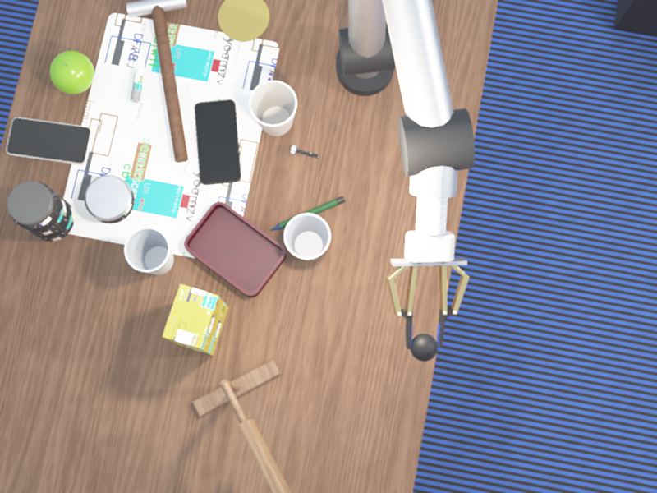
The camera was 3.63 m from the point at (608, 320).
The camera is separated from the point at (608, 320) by 3.63 m.
